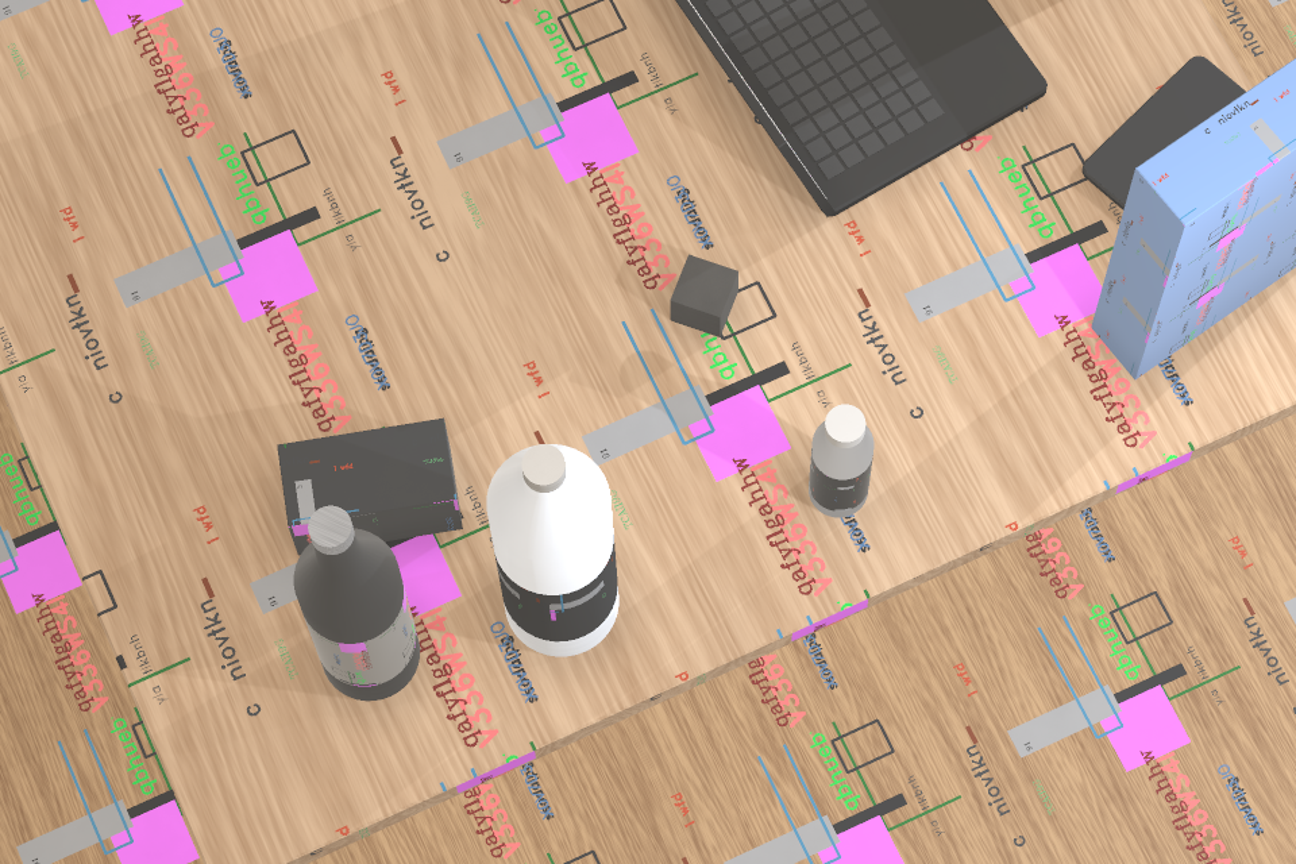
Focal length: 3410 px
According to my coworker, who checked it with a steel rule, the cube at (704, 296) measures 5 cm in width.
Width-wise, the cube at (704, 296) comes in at 5 cm.
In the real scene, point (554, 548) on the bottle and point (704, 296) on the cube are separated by 38 cm, point to point.
